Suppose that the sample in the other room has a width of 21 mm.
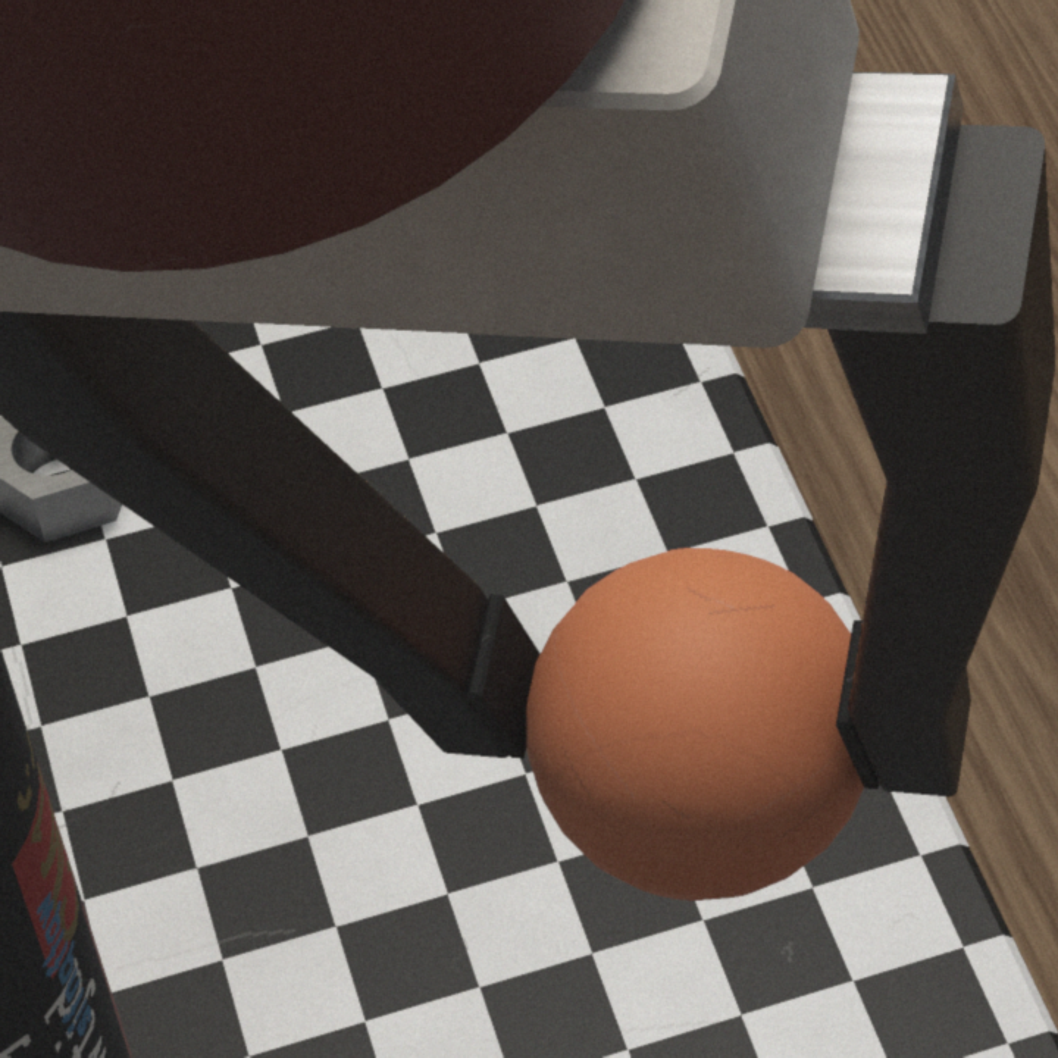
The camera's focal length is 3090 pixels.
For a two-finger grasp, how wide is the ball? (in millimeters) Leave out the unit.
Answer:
38
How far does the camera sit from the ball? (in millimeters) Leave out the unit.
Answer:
356
